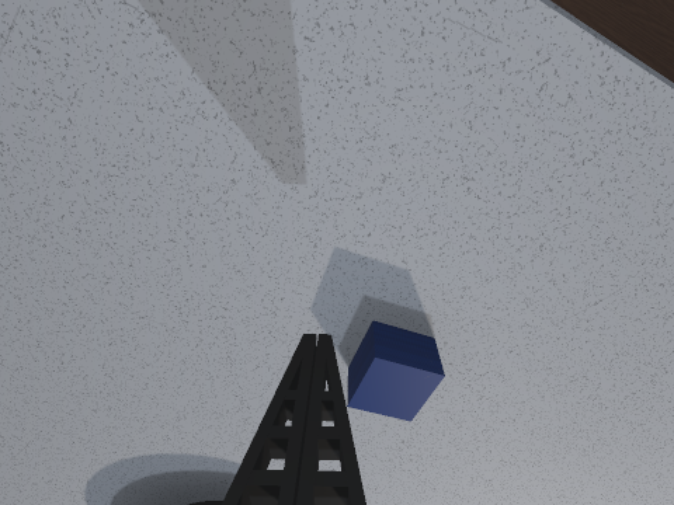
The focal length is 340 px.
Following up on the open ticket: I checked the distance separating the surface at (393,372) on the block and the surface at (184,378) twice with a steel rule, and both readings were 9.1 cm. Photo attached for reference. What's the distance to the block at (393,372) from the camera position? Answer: about 11.6 cm
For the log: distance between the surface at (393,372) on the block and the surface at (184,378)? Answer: 9.1 cm
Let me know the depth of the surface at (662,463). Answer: about 17 cm
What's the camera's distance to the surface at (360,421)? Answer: about 16.1 cm
